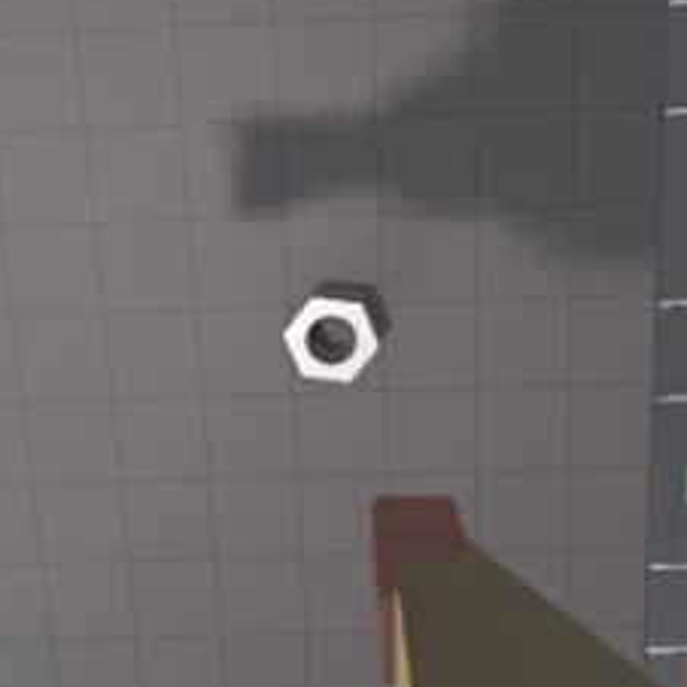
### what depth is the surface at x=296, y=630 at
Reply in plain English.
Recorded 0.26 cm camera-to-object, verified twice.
I think there's been a mix-up: it looks like 0.26 m, not 0.26 cm.

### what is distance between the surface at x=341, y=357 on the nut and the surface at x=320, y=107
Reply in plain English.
About 0.06 m, straight-line.

